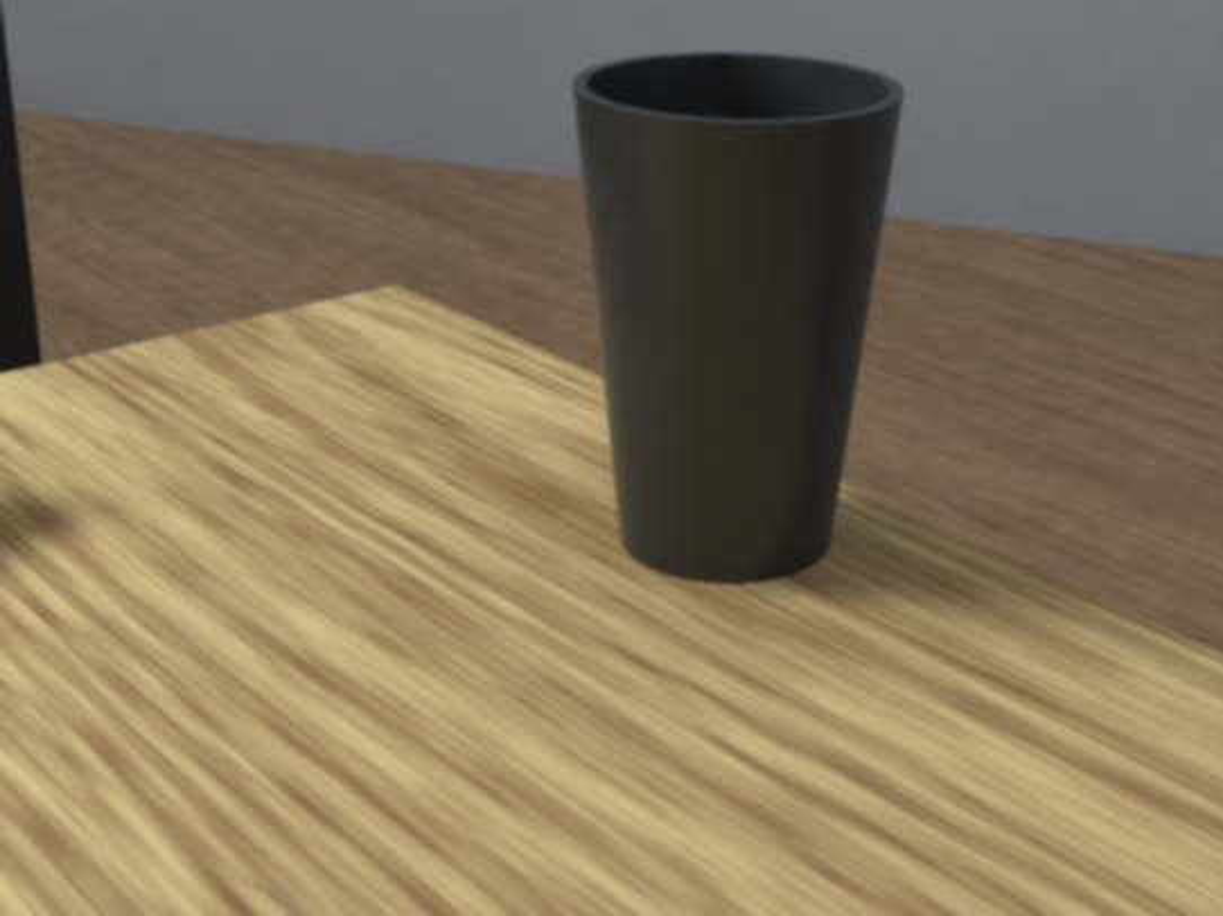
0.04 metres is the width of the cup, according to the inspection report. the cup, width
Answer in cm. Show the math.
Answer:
Actual size ≈ 4.0 cm (given)
Answer: 4.0 cm
